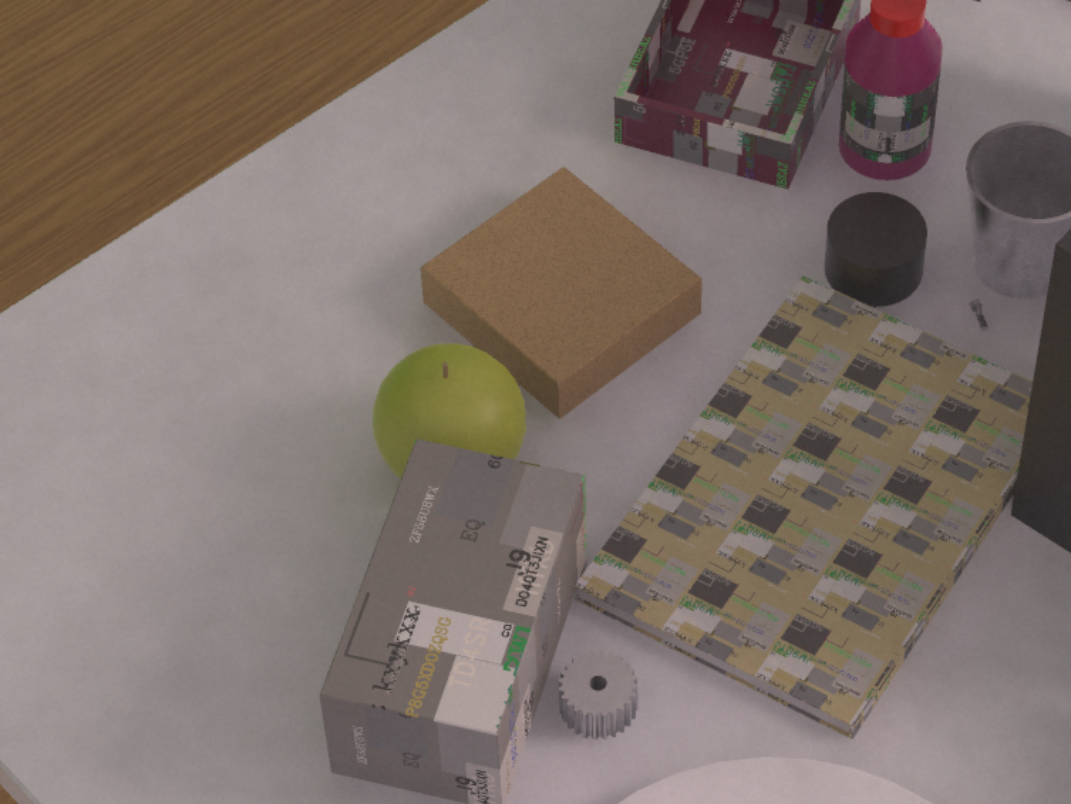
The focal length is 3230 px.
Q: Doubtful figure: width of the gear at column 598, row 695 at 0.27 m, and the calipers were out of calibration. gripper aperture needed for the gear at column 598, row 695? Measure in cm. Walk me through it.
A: Distance from the camera ≈ 159.6 cm
Edge pixels: (559, 695), (636, 695)
Size in pixels = 636 − 559 = 77 px
True size = distance from the camera × size in pixels / focal length = 159.6 × 77 / 3230 = 3.8 cm
